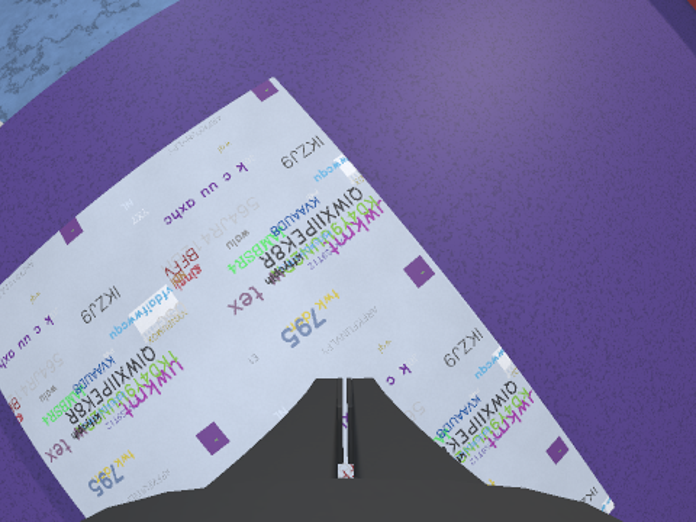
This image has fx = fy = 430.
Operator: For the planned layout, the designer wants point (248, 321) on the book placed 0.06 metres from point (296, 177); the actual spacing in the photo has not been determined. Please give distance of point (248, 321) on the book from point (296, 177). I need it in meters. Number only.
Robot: 0.05
